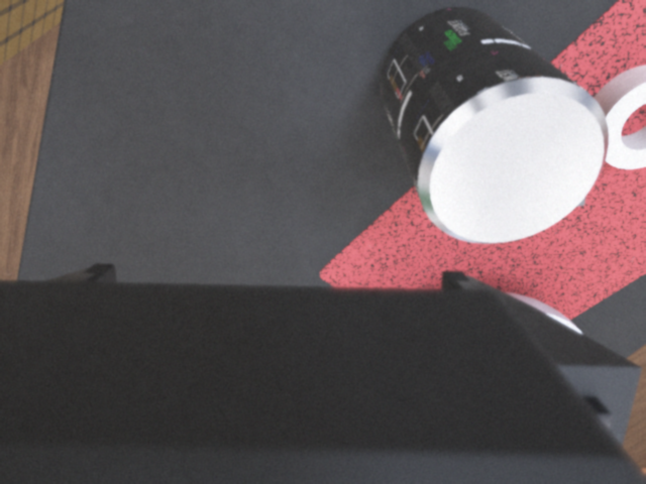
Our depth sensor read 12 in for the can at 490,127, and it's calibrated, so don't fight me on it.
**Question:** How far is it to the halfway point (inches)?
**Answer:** 6 in

